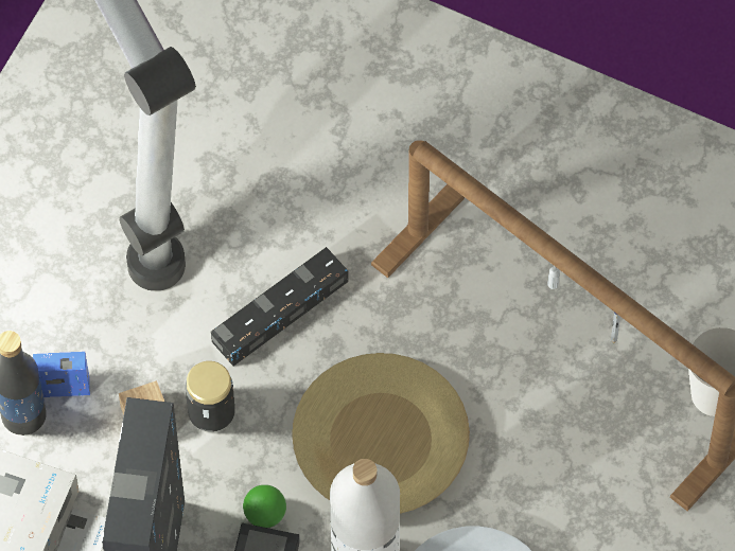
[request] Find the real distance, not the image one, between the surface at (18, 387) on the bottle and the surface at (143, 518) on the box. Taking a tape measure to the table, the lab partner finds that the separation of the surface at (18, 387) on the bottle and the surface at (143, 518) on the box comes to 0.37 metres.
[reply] 0.37 metres.
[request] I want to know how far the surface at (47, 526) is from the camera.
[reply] About 5.32 metres.
